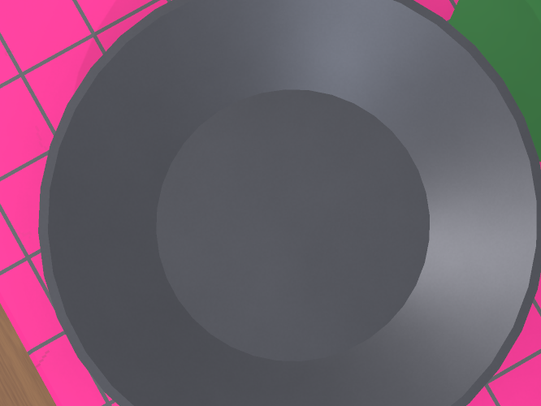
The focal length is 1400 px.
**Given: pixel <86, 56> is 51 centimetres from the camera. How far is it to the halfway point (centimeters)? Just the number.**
25.5

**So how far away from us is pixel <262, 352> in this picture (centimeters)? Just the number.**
49.1

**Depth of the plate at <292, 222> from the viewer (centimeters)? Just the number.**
49.6

